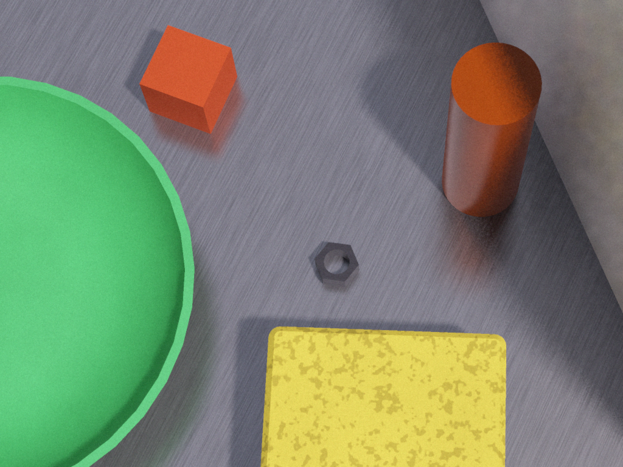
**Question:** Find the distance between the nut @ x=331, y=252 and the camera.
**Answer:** Somewhere near 0.51 m.

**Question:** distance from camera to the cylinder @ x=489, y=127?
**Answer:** The camera is 0.442 m from the cylinder @ x=489, y=127.

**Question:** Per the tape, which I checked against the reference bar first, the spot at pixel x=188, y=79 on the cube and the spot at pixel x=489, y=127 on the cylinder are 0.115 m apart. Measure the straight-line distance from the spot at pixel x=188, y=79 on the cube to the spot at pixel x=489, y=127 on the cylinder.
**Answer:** The stated value is 0.115 m.

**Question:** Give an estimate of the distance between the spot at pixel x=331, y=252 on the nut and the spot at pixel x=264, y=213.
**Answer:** 0.027 m

